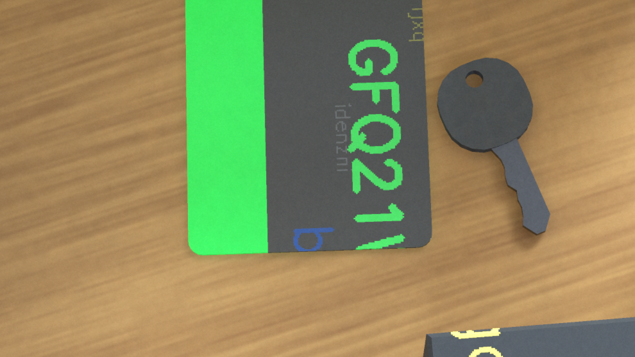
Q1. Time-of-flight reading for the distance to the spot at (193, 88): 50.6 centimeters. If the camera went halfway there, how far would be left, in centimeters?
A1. 25.3 centimeters

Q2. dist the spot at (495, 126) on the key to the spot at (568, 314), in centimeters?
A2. ~5.4 centimeters

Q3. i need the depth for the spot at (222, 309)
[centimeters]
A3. ~49.3 centimeters

